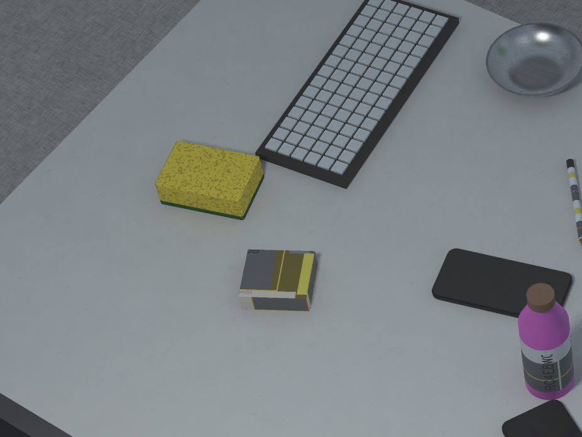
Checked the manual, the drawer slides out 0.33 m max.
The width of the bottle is 0.05 m.
